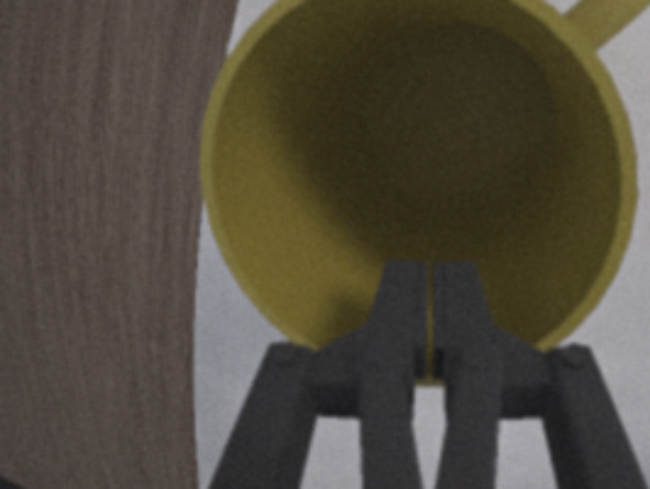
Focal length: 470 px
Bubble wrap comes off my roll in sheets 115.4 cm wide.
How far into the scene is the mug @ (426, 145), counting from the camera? 18 cm.
